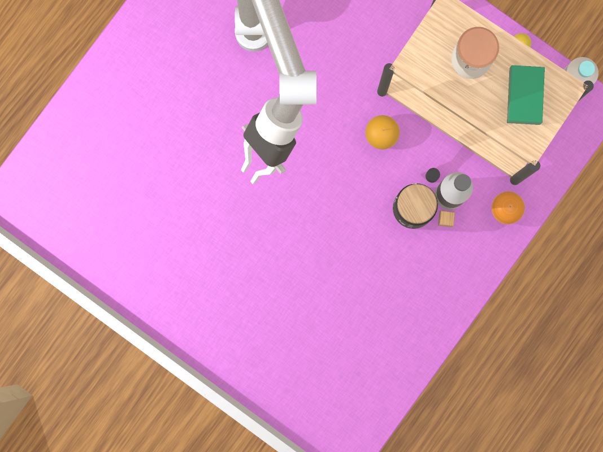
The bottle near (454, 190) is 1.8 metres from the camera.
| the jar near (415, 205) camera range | 1.86 metres |
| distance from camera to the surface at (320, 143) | 1.94 metres |
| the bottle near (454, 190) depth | 1.8 metres |
